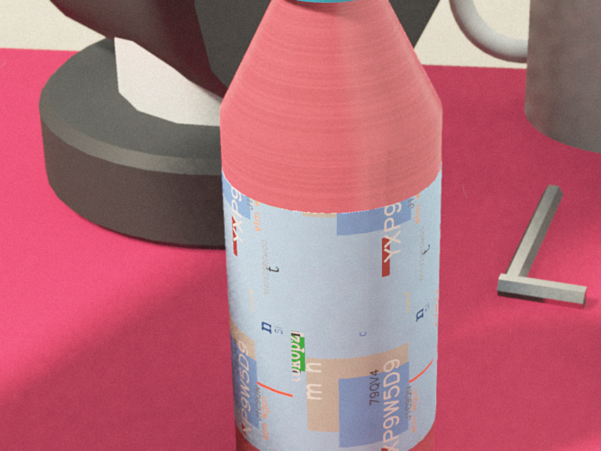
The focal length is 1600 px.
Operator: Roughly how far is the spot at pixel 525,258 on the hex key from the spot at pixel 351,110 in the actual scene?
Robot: Around 17.2cm.
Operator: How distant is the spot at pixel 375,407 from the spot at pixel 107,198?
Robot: Around 17.6cm.
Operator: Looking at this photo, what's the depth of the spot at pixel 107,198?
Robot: Around 55.6cm.
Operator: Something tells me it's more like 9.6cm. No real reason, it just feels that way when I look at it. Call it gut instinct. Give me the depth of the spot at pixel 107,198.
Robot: Around 55.6cm.
